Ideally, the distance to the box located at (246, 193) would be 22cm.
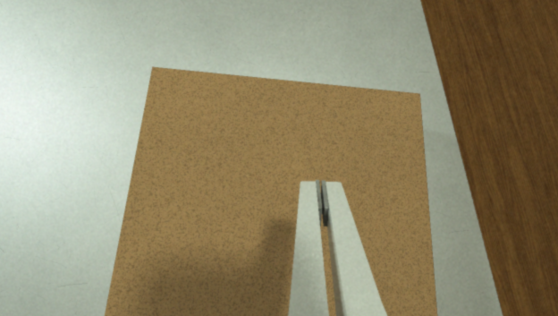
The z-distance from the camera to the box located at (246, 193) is 21cm.
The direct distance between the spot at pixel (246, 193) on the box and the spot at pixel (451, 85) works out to 116cm.
